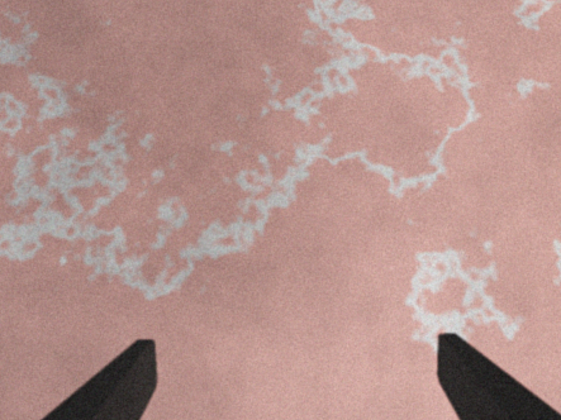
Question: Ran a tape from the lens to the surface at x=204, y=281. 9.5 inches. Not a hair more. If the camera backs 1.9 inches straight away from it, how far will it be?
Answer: 11.4 inches

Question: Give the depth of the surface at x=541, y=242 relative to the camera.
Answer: approx. 9.5 inches

